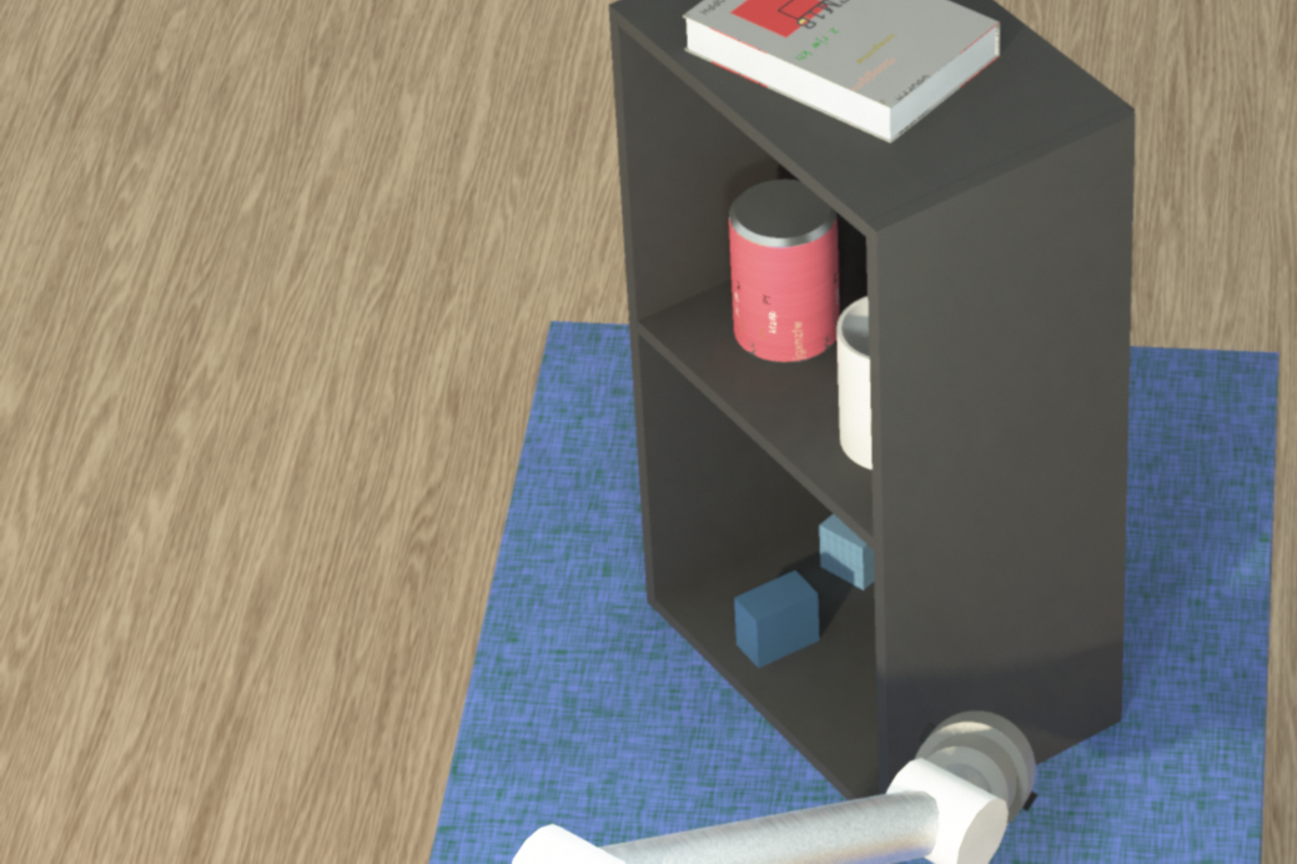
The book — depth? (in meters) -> 3.05 m
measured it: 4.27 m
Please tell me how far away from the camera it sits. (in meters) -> 4.27 m
